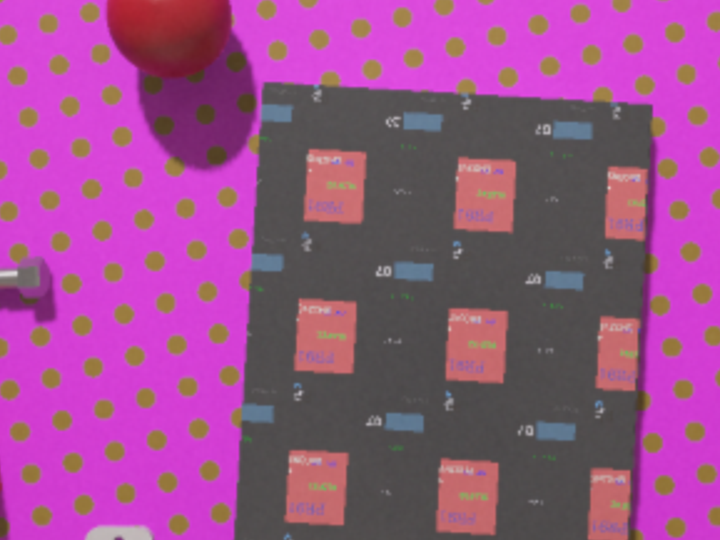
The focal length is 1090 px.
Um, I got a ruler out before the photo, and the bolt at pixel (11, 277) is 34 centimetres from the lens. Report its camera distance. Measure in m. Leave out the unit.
0.34
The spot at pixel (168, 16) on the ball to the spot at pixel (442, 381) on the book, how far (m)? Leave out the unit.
0.133
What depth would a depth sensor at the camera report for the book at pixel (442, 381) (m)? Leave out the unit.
0.327
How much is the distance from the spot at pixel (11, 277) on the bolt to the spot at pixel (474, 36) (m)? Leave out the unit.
0.162
